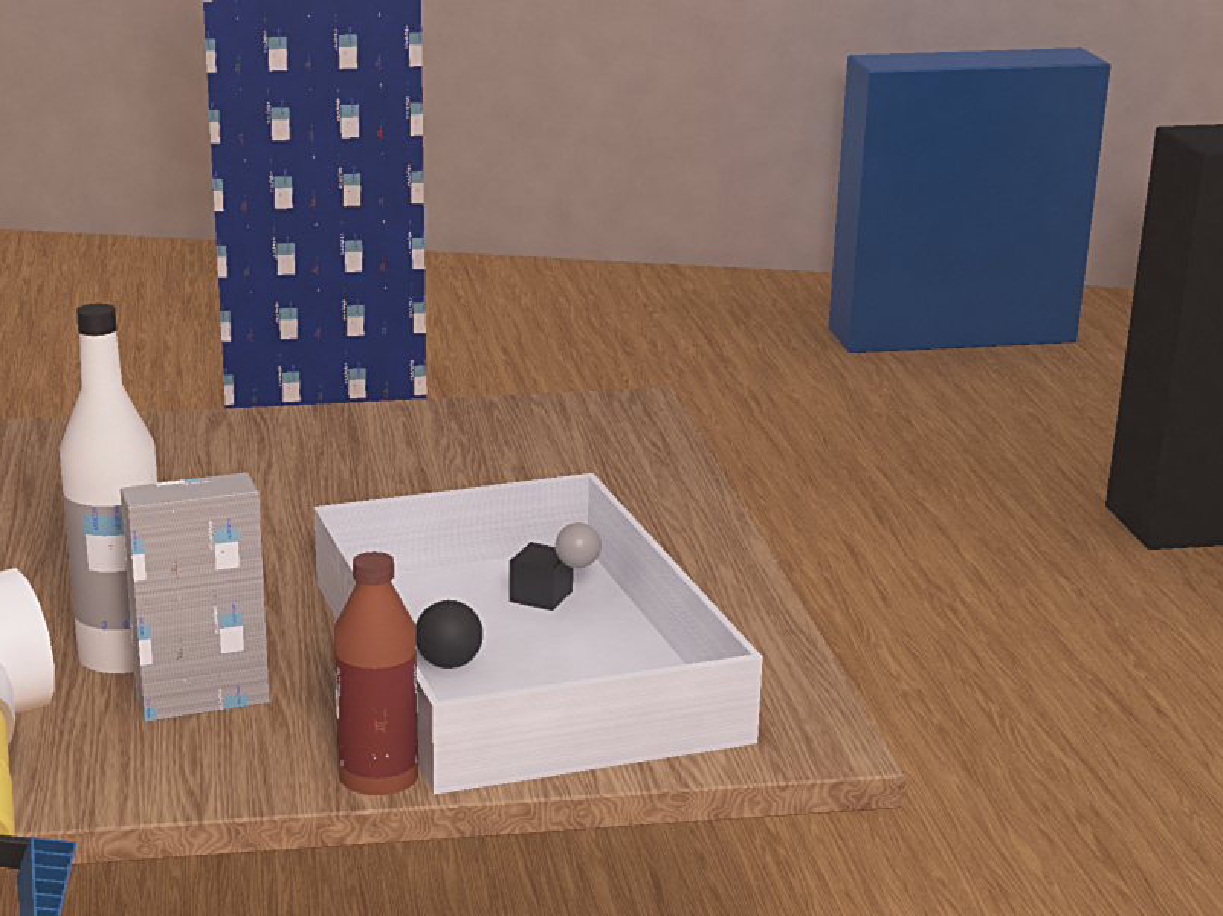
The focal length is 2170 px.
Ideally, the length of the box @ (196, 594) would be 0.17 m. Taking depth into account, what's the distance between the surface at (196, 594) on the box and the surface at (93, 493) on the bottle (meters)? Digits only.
0.12
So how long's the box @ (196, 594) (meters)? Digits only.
0.19
